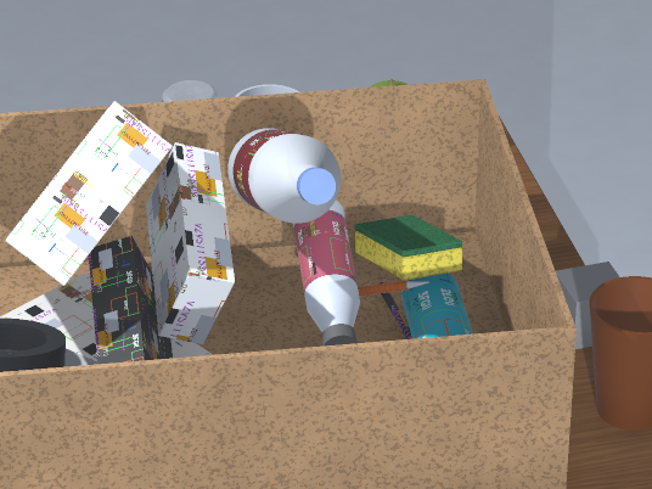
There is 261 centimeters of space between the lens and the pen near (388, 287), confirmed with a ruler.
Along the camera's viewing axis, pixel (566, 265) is 274 centimeters out.
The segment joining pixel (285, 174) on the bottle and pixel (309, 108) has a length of 26 centimeters.
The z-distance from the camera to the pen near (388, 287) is 261 centimeters.
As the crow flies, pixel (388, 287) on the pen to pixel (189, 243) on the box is 23 centimeters.
